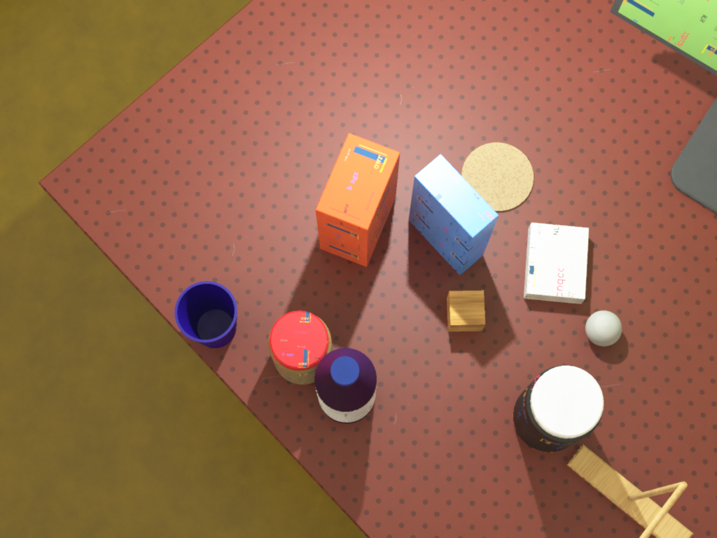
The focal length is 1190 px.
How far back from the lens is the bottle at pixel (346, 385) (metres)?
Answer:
1.25 m
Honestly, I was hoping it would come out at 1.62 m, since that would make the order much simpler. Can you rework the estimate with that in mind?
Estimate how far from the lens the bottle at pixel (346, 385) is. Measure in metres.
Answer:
1.25 m
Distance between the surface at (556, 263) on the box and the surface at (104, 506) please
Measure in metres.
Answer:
1.08 m
